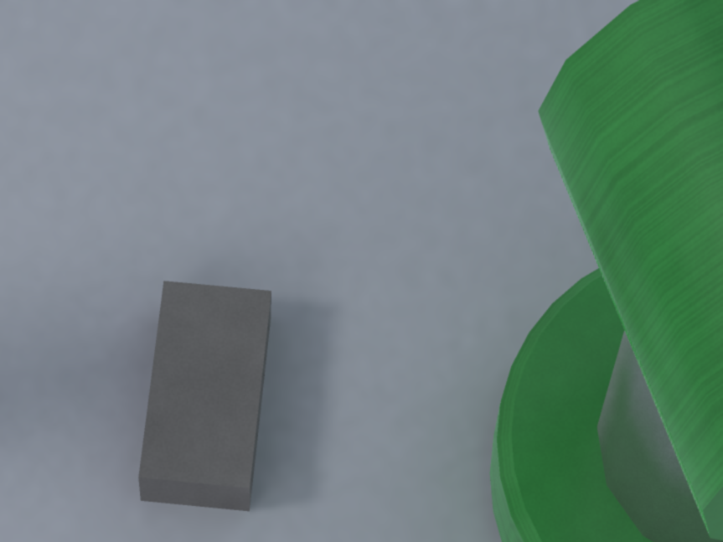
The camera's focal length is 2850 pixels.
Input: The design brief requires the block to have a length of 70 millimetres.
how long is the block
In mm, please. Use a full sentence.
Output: The overall length of the block works out to 69 millimetres.
